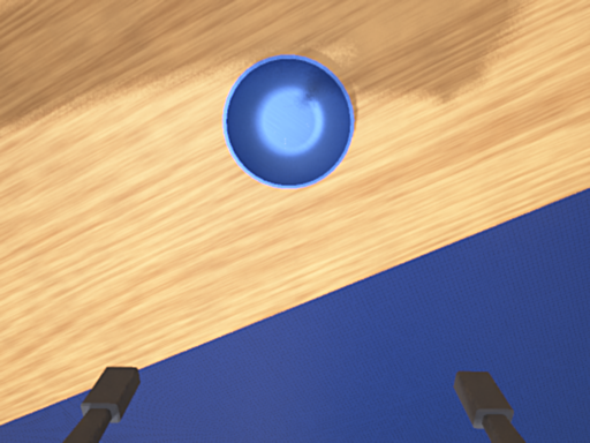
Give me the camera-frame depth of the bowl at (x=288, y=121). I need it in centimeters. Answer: The depth is 36.9 centimetres.
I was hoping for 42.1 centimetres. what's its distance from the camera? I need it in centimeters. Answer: Somewhere near 36.9 centimetres.
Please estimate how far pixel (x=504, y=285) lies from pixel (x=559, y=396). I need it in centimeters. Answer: roughly 61.6 centimetres
